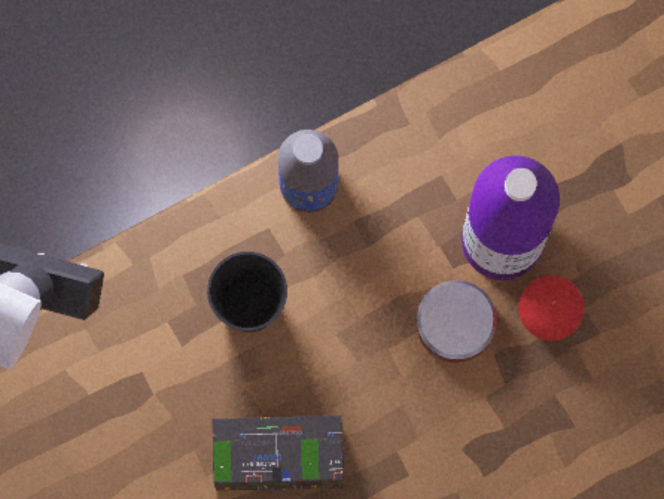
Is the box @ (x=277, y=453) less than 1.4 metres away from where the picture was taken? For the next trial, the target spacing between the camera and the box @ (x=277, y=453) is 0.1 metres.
No

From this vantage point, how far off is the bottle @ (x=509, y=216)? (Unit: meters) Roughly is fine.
2.9

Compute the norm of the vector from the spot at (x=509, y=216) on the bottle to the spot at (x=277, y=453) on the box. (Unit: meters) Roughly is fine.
0.4

